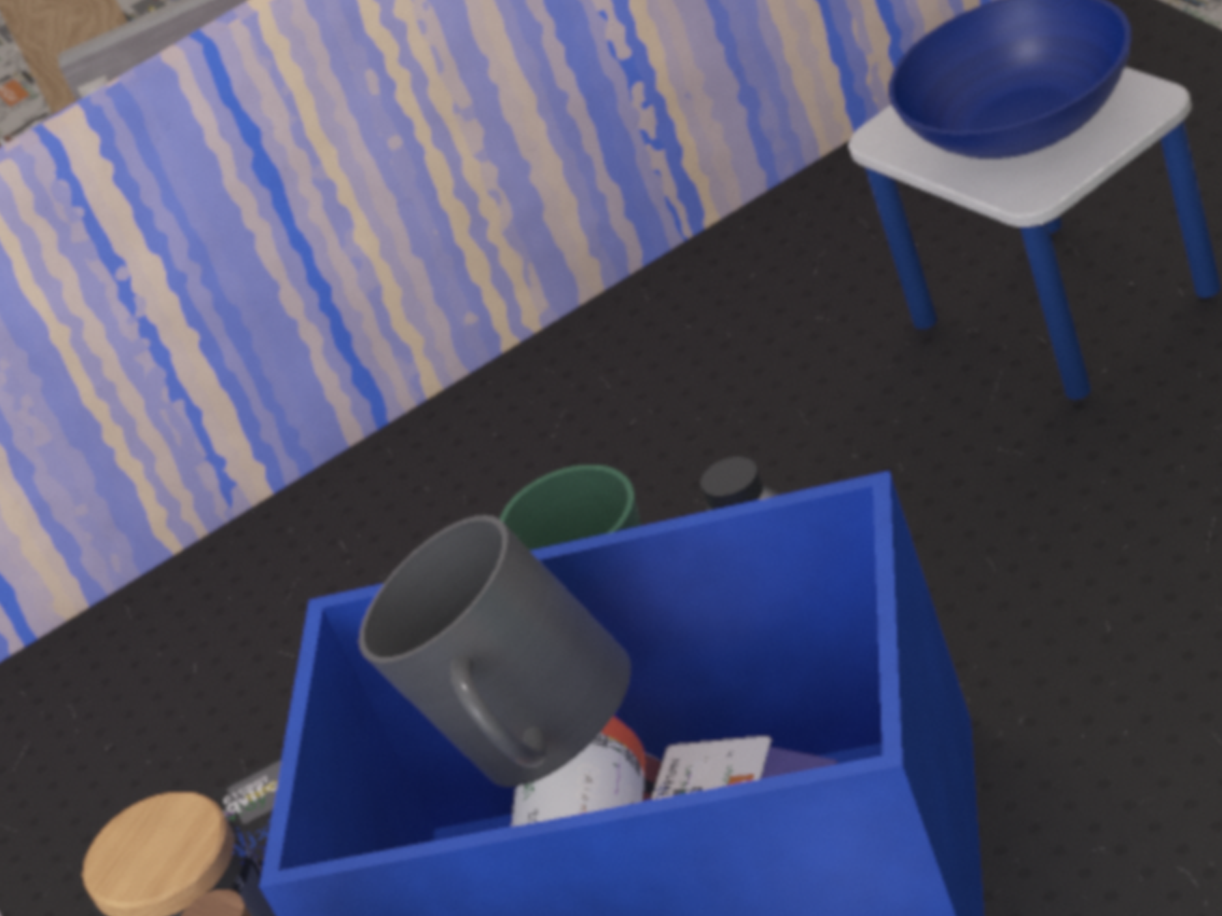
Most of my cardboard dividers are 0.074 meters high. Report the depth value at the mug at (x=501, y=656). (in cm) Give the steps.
Actual size ≈ 8.8 cm
Opposite edges: (430, 718), (563, 586)
Size in the image = √((563 − 430)² + (718 − 586)²) = 187 px
Focal length ≈ 2930 px
Distance from the camera = focal length × actual size / size in the image = 2930 × 8.8 / 187 = 137.9 cm
